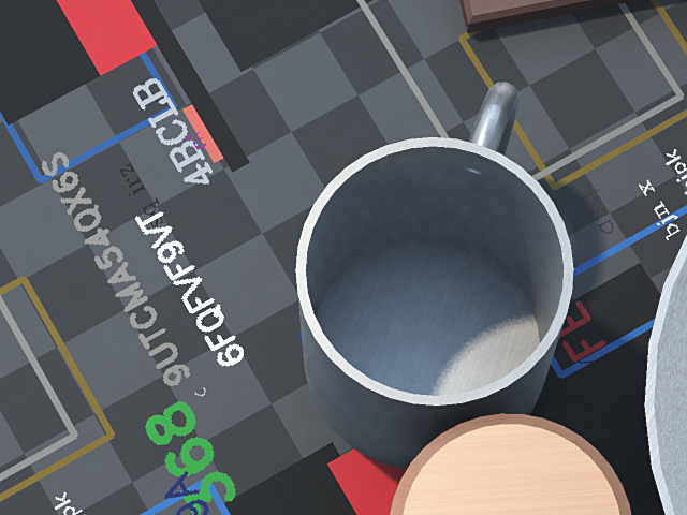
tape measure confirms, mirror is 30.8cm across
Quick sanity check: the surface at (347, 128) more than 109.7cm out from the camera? No
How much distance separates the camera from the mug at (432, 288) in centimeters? 90cm
